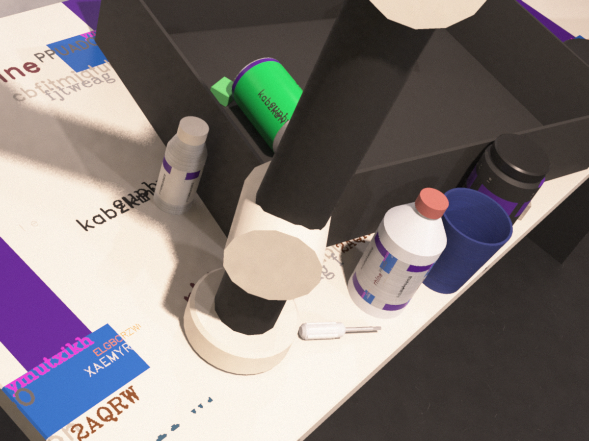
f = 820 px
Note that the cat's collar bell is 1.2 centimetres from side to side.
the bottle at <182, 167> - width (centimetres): 4.2
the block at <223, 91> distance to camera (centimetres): 102.6
